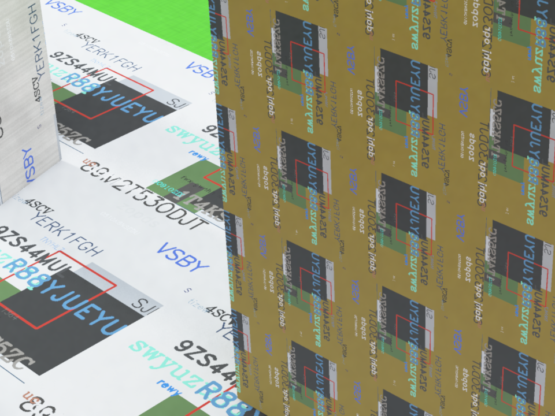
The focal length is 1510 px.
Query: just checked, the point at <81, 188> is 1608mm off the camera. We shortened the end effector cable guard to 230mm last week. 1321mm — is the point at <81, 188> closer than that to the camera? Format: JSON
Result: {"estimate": false}
